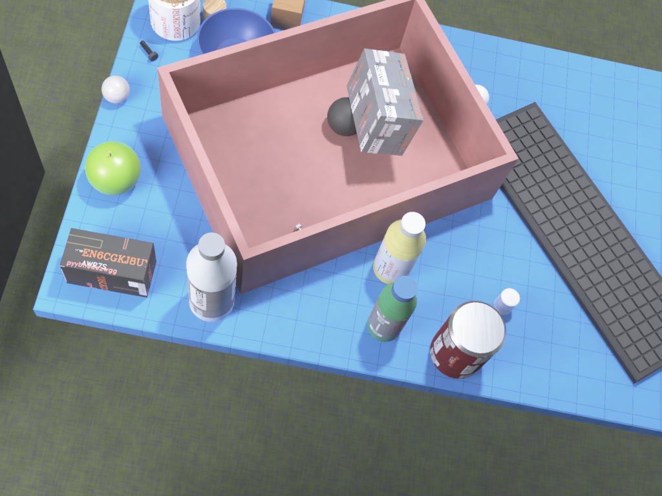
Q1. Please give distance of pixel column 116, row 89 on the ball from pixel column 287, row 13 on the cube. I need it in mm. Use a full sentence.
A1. The direct distance between pixel column 116, row 89 on the ball and pixel column 287, row 13 on the cube works out to 287 millimetres.

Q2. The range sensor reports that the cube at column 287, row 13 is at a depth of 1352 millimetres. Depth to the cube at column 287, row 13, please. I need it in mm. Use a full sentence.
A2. The depth at the cube at column 287, row 13 is 1352 millimetres.

